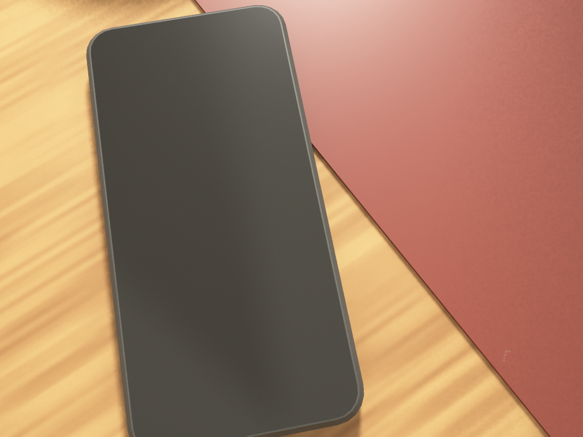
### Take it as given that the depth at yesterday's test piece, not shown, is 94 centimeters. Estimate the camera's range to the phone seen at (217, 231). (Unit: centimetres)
20.8 centimeters

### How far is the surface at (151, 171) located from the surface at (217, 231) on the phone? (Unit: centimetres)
3 centimeters

